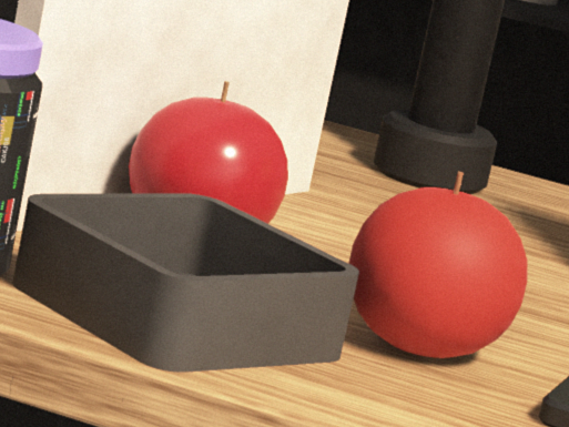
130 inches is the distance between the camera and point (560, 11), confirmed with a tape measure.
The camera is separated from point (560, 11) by 130 inches.
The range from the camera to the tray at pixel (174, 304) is 48 inches.
